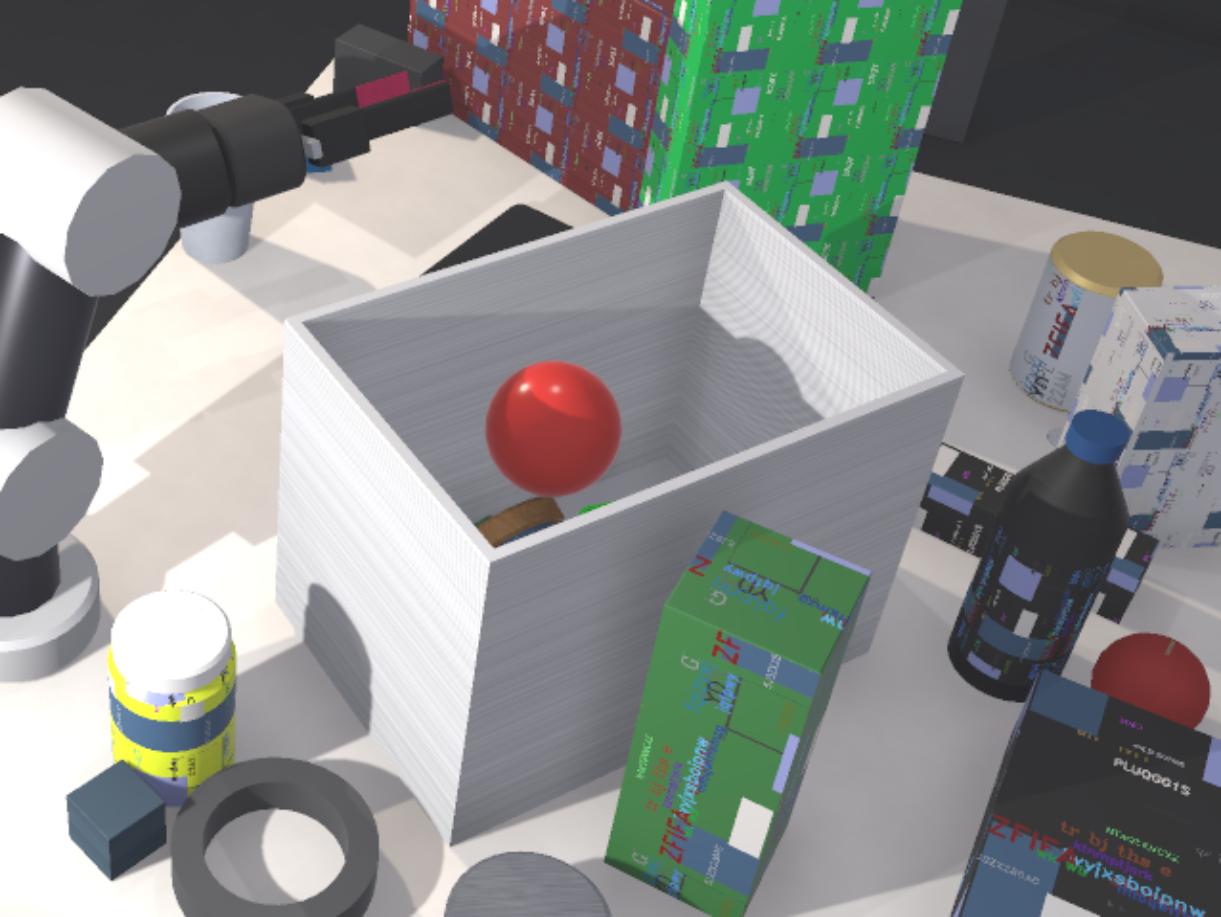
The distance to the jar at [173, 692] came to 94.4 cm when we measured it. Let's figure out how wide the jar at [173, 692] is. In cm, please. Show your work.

Depth ≈ 94.4 cm (from the question)
Edge pixels: (110, 698), (234, 698)
Size in the image = 234 - 110 = 124 px
Focal length ≈ 1820 px
True size = depth × size in the image / focal length = 94.4 × 124 / 1820 = 6.4 cm
